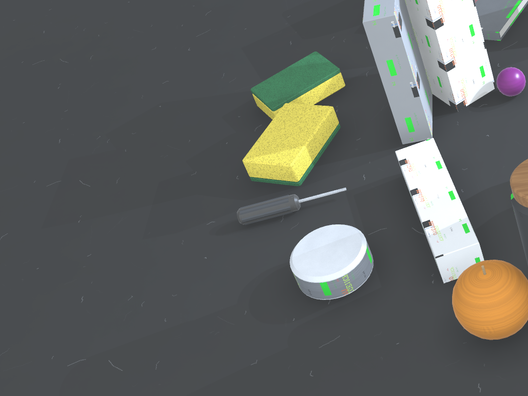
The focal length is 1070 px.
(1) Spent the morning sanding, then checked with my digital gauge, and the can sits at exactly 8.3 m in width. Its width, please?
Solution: I think there's been a mix-up: it looks like 8.3 centimetres, not 8.3 m.
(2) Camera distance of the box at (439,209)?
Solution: About 112.2 centimetres.
